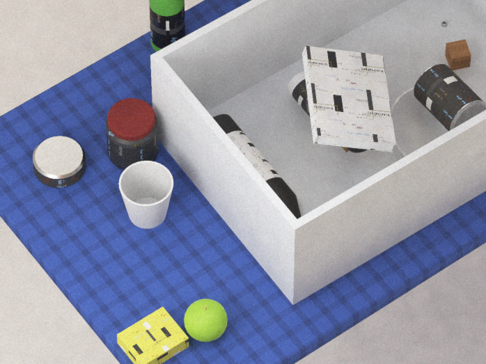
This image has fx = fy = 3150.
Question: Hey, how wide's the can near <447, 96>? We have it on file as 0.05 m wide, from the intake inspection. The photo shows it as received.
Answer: 0.05 m.

